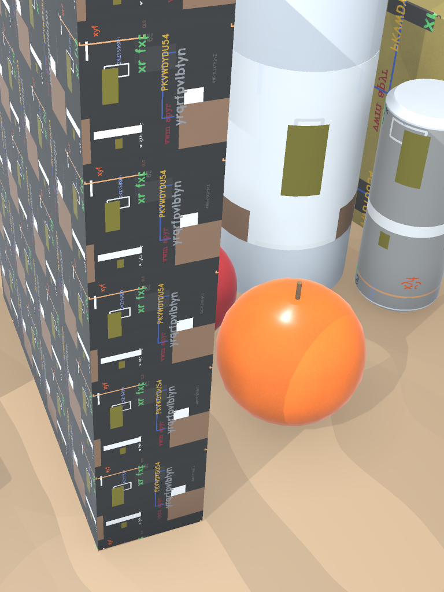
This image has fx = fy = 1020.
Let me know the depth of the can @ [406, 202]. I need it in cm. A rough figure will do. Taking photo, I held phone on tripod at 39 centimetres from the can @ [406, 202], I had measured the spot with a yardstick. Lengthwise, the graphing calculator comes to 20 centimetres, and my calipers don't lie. 39 centimetres.
